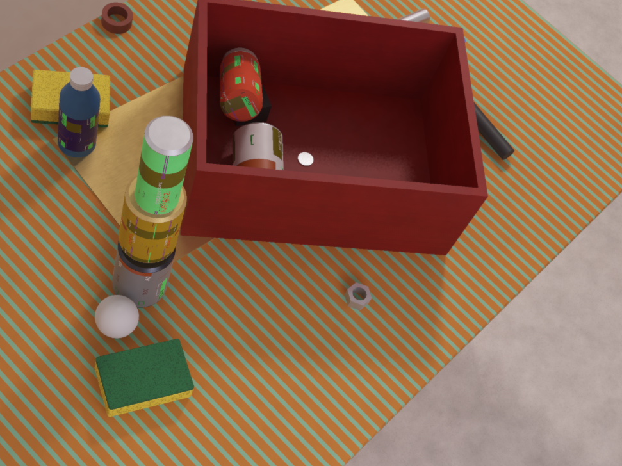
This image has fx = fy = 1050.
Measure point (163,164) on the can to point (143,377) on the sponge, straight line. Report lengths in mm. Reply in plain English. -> My estimate is 327 millimeters.
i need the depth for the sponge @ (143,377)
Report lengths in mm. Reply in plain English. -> It's roughly 1341 millimeters from the lens.
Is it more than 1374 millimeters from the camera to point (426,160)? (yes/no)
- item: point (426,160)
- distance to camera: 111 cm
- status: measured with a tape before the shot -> no
